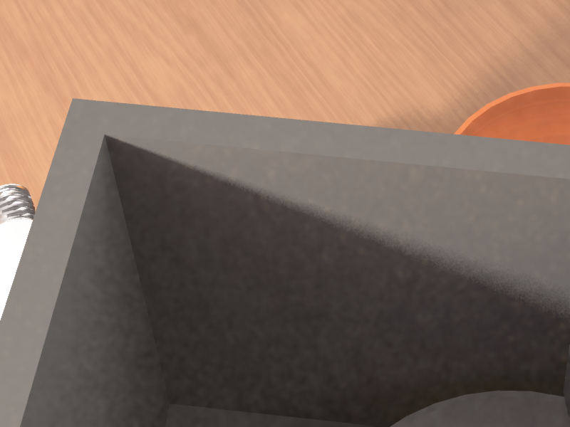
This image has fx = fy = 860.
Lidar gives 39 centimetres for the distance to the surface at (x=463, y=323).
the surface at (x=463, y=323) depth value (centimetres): 39
